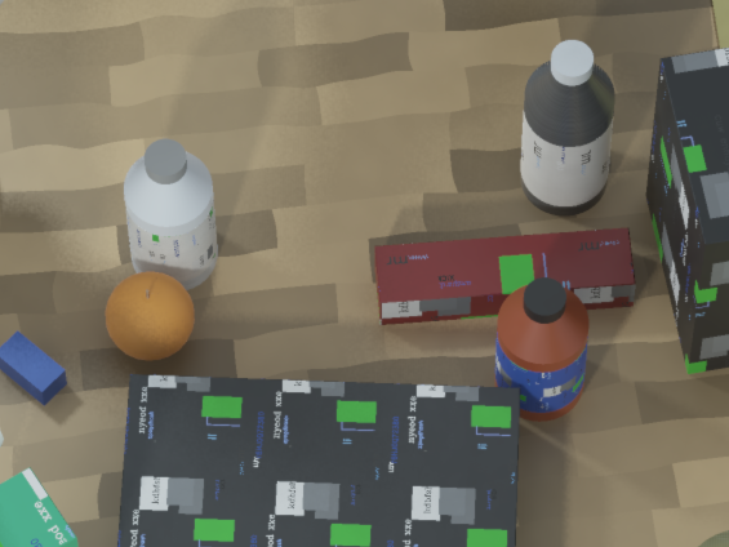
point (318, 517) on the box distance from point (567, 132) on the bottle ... 0.33 metres
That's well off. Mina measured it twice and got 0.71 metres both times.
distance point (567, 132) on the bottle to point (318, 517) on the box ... 0.71 metres
